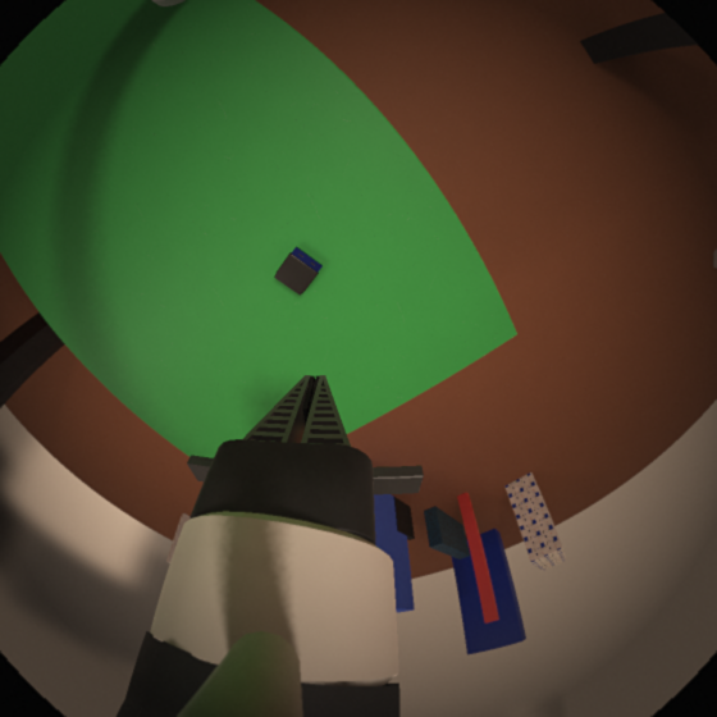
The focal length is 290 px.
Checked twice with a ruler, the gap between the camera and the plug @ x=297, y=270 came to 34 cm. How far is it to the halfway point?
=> 17 cm
